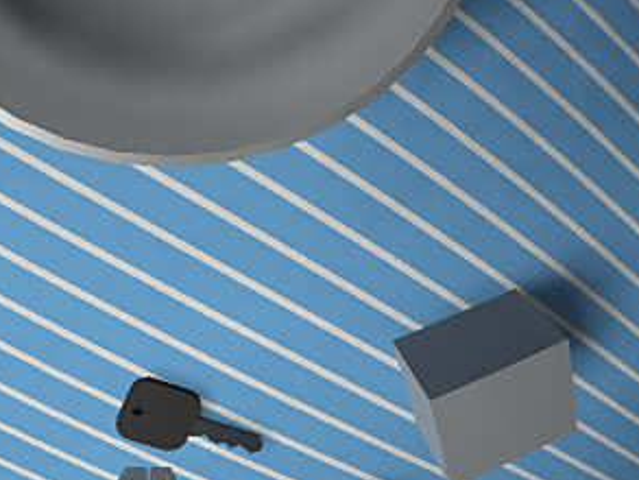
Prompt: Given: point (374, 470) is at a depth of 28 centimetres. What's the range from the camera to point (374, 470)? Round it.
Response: 28 centimetres.

